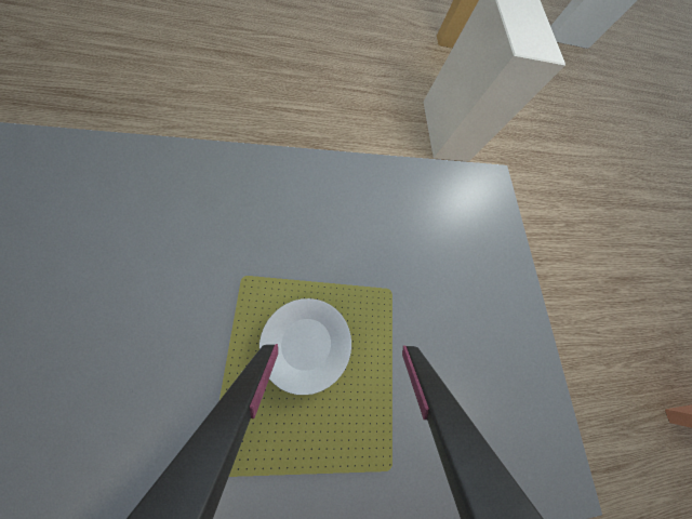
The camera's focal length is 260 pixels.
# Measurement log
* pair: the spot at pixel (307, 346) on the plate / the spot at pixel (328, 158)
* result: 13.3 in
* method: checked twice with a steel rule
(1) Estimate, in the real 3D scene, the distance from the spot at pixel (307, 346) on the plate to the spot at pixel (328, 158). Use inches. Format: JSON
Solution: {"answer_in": 13.3}
